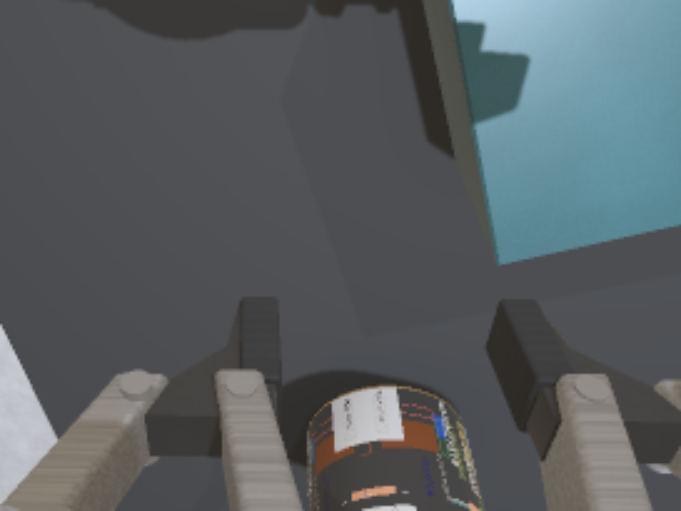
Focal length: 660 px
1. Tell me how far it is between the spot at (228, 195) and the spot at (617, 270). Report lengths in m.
Approximately 0.153 metres.
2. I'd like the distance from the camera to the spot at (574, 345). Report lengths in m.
Approximately 0.303 metres.
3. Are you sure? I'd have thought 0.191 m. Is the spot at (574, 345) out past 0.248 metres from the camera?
Yes.
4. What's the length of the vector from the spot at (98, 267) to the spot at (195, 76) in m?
Approximately 0.095 metres.
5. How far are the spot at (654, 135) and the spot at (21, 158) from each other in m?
Approximately 0.198 metres.
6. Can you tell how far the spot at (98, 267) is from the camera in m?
Approximately 0.261 metres.
